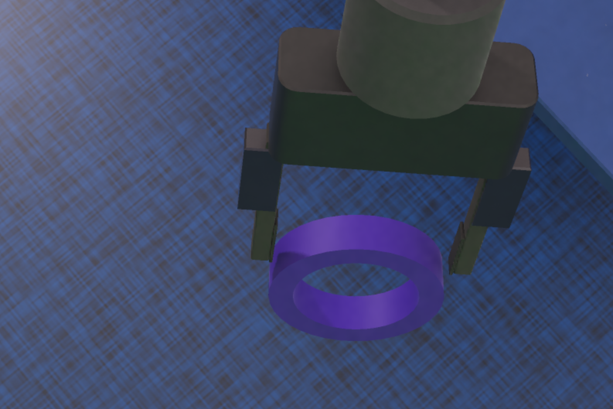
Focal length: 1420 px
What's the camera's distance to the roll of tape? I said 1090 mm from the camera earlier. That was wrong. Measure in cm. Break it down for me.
True span ≈ 10.2 cm
Edge pixels: (269, 277), (442, 277)
Apparent span = 442 - 269 = 173 px
Distance from the camera = focal length * true span / apparent span = 1420 * 10.2 / 173 = 83.7 cm
